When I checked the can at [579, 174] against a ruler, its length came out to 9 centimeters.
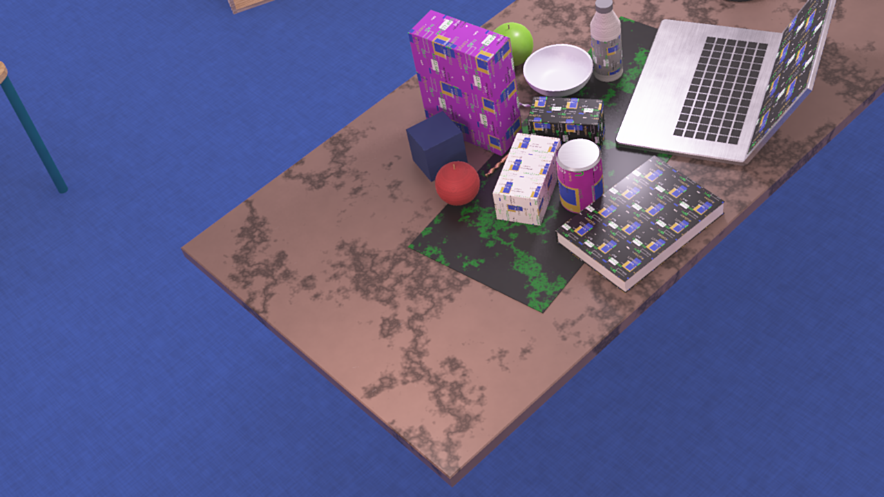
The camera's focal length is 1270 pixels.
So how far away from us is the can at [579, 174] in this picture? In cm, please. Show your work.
Physical size ≈ 9.0 cm (given)
Opposite edges: (577, 139), (583, 209)
Size in the image = √((583 − 577)² + (209 − 139)²) = 70 px
Depth = focal length × physical size ÷ size in the image = 1270 × 9.0 ÷ 70 = 163.3 cm
